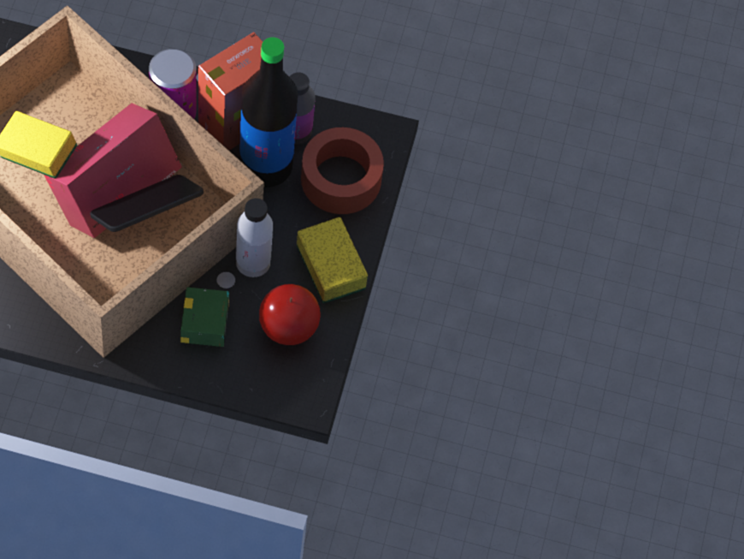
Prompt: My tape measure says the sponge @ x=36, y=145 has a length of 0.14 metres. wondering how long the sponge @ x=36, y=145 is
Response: 0.14 metres

